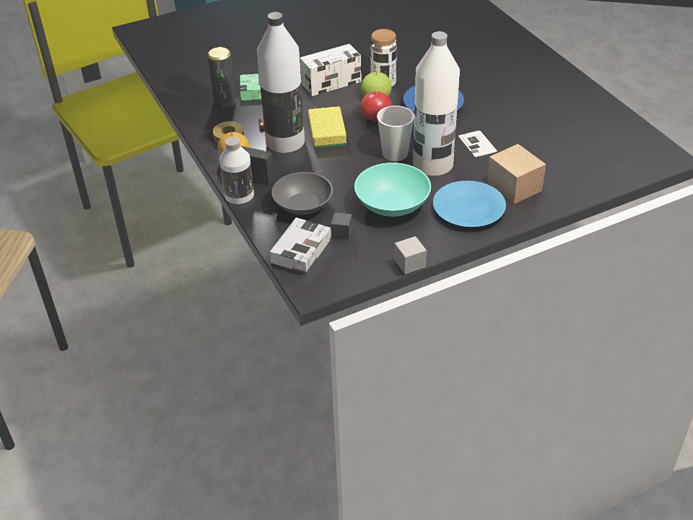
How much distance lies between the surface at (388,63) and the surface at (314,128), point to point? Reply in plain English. They're about 0.27 m apart.
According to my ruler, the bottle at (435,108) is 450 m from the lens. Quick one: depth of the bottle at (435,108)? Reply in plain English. I think there's been a mix-up: it looks like 1.91 m, not 450 m.
